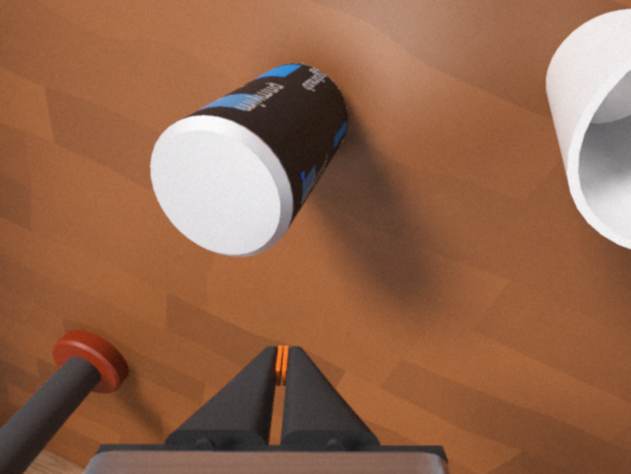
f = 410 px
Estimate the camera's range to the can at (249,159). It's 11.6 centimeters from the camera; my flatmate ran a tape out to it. 11.6 centimeters.
